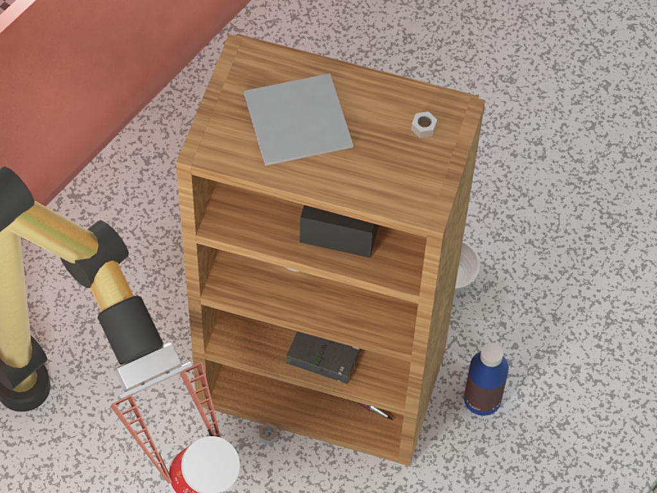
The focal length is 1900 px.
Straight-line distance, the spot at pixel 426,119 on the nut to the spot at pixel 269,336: 50 centimetres.
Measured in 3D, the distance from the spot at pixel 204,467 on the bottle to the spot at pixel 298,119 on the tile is 42 centimetres.
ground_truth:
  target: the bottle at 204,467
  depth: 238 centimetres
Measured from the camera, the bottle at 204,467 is 238 centimetres away.
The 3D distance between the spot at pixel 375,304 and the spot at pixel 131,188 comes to 65 centimetres.
